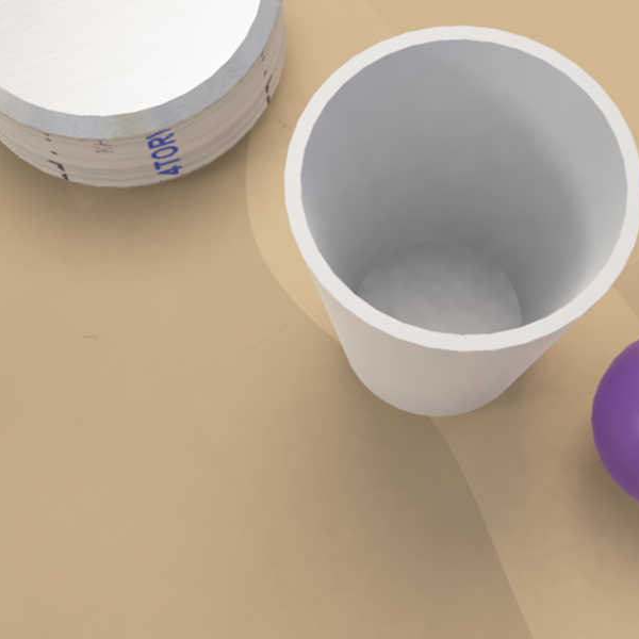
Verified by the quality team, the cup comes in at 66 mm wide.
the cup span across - 66 mm
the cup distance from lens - 294 mm
